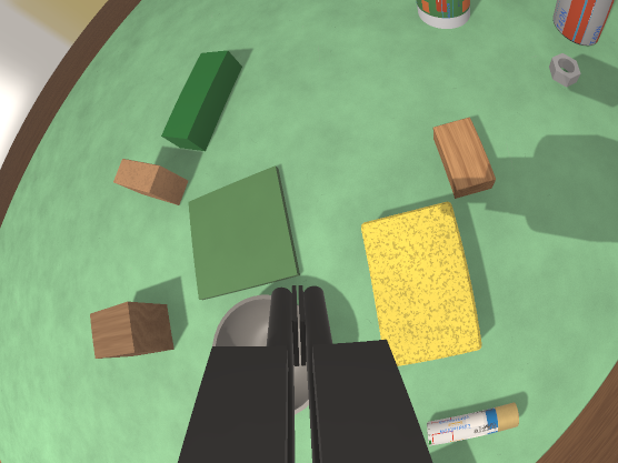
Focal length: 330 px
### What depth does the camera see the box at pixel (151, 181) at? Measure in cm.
28.6 cm

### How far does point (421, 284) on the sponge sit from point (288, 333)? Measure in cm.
14.4 cm

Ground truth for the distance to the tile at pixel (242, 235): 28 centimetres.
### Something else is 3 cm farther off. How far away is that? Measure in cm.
31 cm

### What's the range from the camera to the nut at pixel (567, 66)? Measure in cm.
20.9 cm

